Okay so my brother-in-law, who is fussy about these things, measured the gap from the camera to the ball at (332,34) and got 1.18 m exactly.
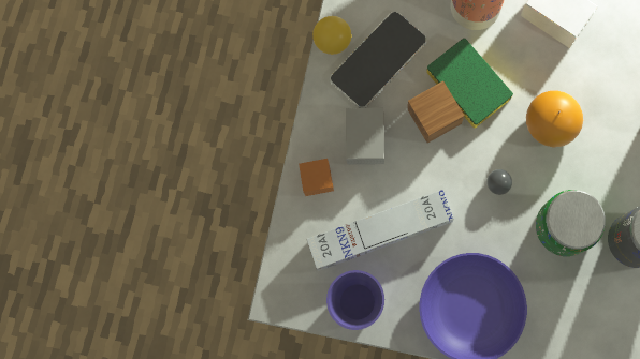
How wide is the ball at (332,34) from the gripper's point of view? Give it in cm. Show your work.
Distance from the camera = 118.0 cm (given)
Edge pixels: (313, 35), (350, 35)
Size in the image = 350 - 313 = 37 px
Focal length ≈ 1000 px
True size = distance from the camera * size in the image / focal length = 118.0 * 37 / 1000 = 4.4 cm
